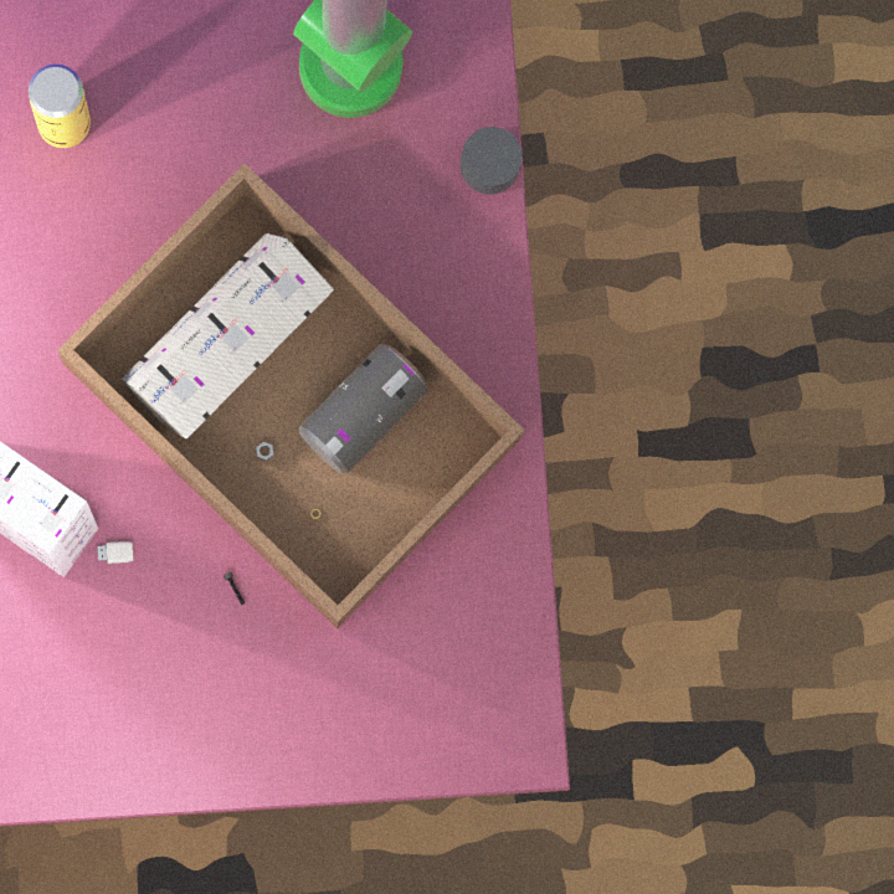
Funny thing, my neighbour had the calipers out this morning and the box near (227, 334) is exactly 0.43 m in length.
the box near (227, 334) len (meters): 0.43
